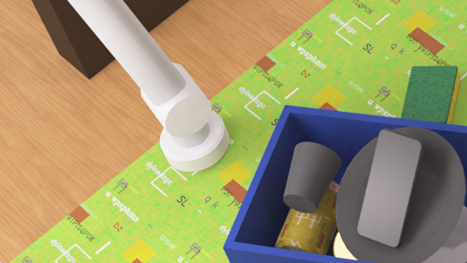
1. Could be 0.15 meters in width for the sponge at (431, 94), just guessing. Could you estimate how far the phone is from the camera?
The phone sits 3.07 meters from the camera.
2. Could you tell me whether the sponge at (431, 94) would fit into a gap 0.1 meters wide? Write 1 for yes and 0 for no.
1
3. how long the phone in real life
Along its longest axis, the phone measures 0.16 meters.
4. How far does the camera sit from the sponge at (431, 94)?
Seen from the camera, the sponge at (431, 94) lies at a depth of 3.3 meters.
